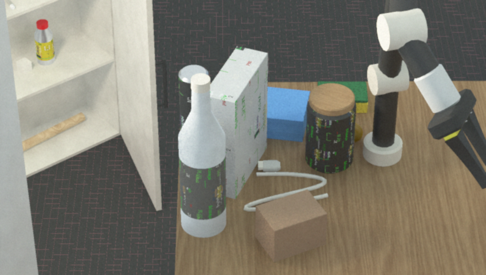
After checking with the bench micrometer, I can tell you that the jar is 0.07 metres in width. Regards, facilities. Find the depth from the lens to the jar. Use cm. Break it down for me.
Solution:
Real size ≈ 7.0 cm (given)
Opposite edges: (306, 127), (354, 129)
Size in the image = sqrt((354 - 306)^2 + (129 - 127)^2) = 48 px
Focal length ≈ 1430 px
Distance = focal length * real size / size in the image = 1430 * 7.0 / 48 = 208.5 cm
